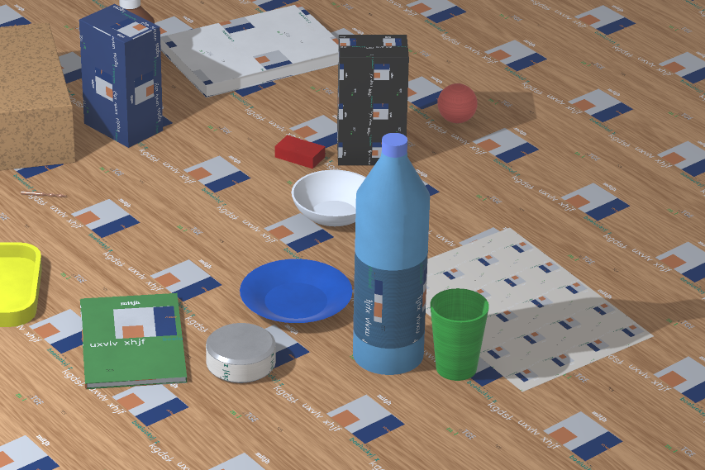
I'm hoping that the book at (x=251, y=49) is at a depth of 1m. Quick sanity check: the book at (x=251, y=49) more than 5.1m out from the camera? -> nope
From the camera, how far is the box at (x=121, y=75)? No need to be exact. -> approx. 3.4m
